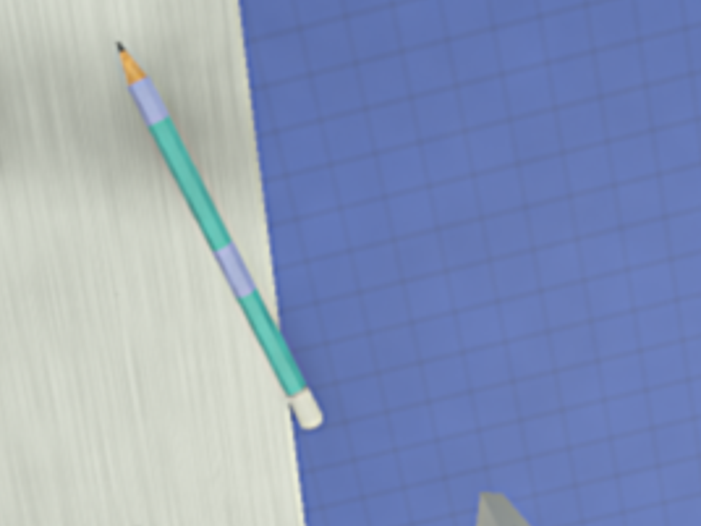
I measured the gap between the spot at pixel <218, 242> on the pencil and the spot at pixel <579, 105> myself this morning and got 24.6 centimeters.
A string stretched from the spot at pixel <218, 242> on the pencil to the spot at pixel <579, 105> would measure 24.6 centimeters.
